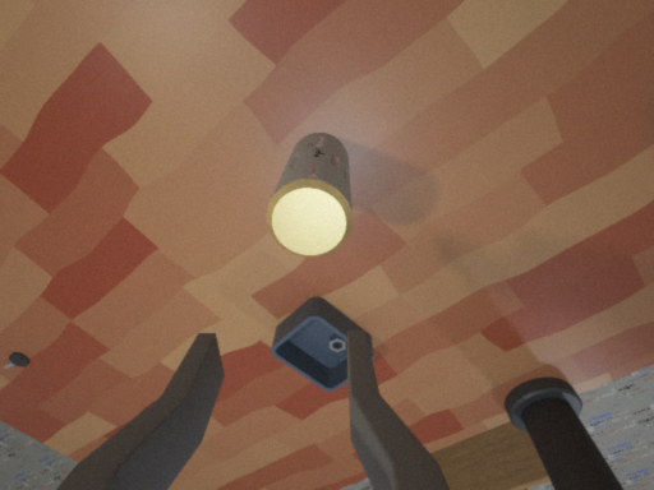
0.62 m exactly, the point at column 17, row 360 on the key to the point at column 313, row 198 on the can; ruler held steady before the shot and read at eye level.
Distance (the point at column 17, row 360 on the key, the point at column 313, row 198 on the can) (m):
0.62
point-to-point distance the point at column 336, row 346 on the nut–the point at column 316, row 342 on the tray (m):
0.031
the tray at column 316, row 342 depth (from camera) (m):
0.535
